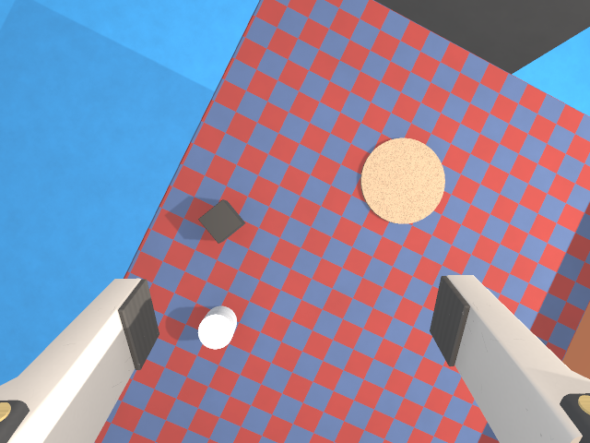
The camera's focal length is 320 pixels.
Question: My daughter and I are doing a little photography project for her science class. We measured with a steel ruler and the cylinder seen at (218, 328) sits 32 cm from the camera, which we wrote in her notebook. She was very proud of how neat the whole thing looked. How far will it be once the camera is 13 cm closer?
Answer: 19 cm.

